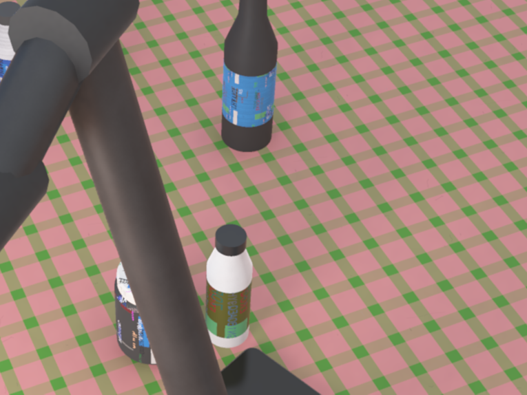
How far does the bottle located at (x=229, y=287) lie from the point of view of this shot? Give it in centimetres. 124 cm
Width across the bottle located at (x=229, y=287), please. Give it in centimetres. 4 cm
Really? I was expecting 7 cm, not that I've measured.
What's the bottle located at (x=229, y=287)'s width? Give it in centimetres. 4 cm
